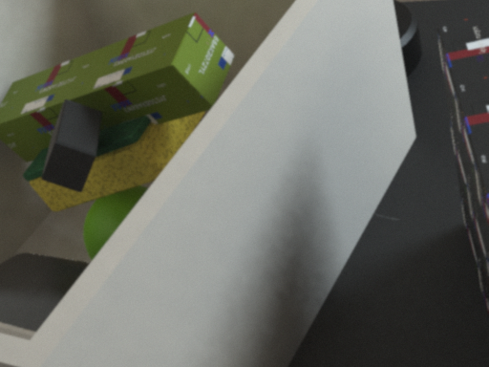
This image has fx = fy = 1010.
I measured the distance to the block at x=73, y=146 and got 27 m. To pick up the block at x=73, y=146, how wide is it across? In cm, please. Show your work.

27 m can't be right, so I'll go by the picture.
Depth ≈ 58.1 cm
Edge pixels: (51, 138), (96, 153)
Size in the image = √((96 − 51)² + (153 − 138)²) = 47 px
True size = depth × size in the image / focal length = 58.1 × 47 / 1010 = 2.7 cm
